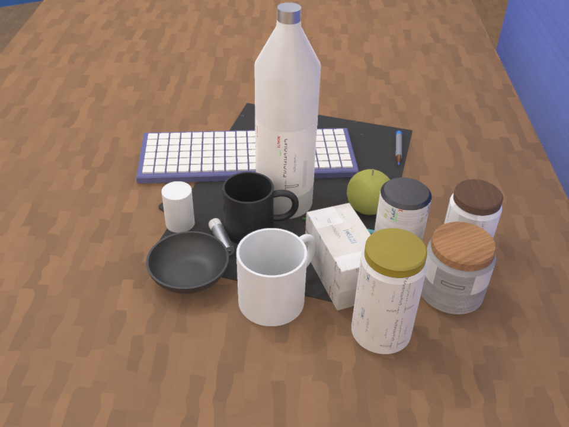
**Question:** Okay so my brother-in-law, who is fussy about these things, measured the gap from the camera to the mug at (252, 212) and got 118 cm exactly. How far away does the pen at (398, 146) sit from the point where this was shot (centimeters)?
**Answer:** 147.7

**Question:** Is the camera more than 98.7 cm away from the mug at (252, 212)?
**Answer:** Yes.

